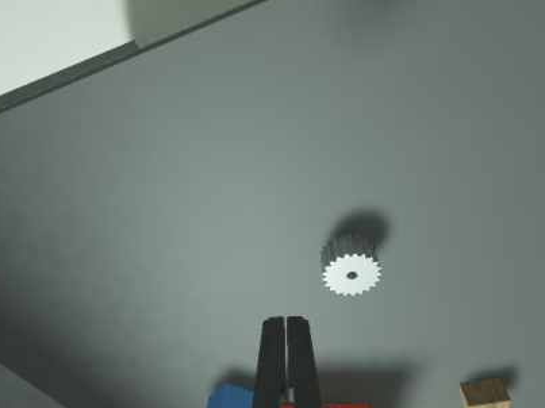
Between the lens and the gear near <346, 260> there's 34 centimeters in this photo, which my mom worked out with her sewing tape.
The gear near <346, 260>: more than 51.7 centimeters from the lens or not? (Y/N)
N
